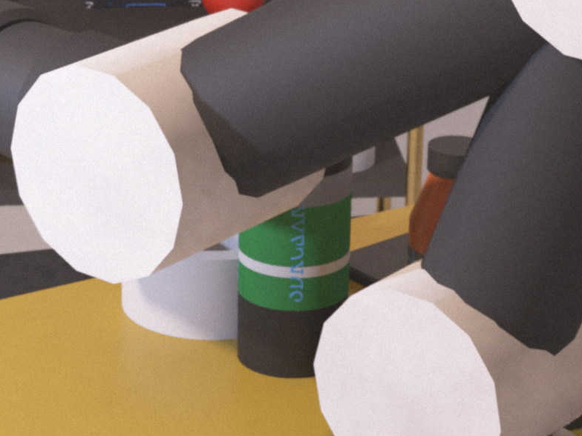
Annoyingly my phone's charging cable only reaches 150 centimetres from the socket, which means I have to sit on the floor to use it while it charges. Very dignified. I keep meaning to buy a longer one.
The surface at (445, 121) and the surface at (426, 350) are 264.2 centimetres apart.
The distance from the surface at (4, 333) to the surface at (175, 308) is 9.6 centimetres.
